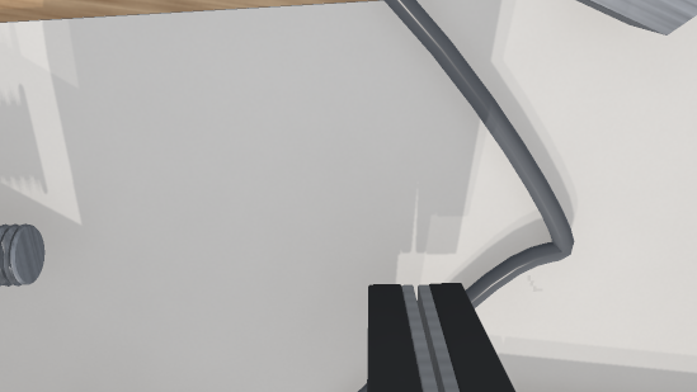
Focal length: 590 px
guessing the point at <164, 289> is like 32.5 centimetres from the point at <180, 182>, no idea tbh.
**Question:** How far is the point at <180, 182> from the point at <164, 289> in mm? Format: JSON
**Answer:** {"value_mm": 26}

